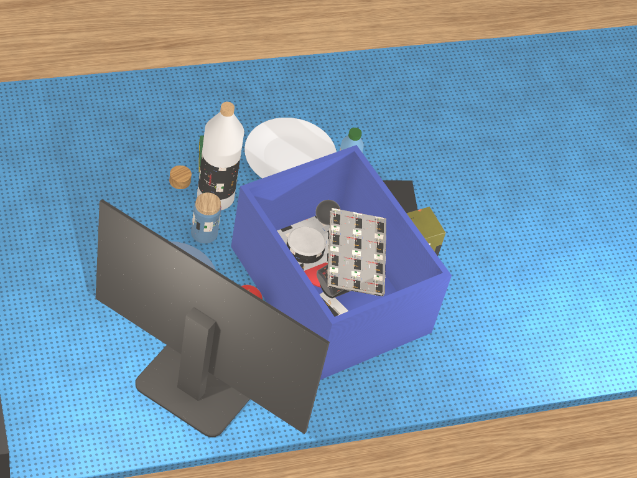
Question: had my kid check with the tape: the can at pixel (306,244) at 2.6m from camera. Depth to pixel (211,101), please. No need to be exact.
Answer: 2.9m

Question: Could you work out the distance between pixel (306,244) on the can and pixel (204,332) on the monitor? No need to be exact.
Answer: 0.3m

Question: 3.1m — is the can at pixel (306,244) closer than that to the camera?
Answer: yes

